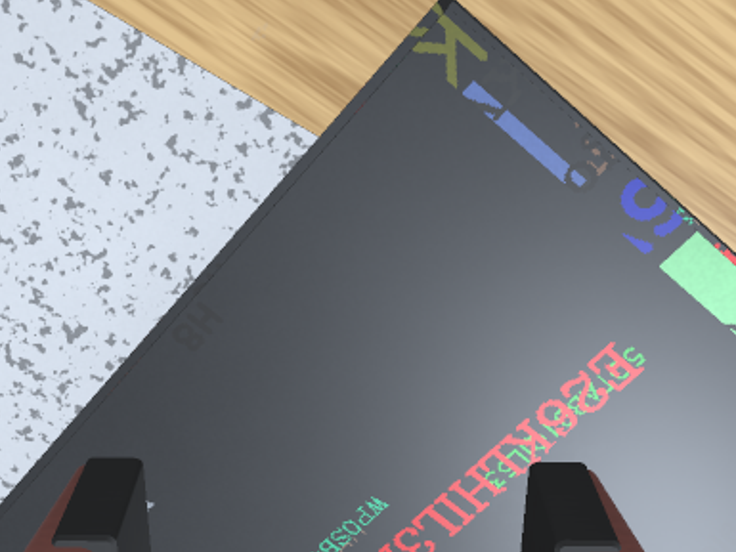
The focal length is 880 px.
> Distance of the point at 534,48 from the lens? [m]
0.136 m
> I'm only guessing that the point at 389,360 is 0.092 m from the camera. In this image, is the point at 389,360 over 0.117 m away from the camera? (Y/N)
Y
